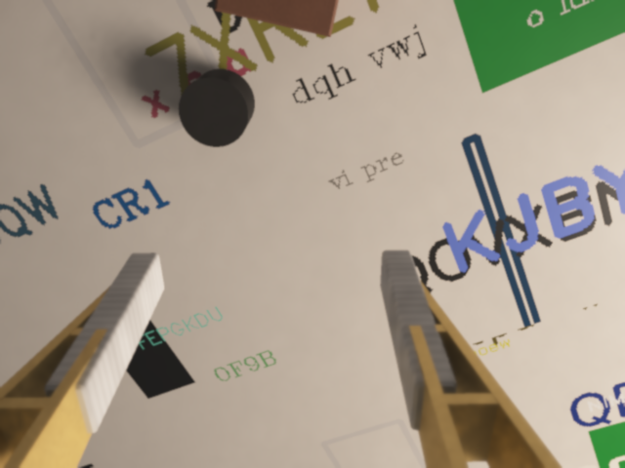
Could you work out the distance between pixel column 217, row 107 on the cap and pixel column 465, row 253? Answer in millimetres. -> 130
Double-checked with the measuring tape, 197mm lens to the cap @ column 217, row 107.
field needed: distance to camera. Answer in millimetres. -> 197
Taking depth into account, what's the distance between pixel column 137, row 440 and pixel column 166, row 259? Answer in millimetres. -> 127
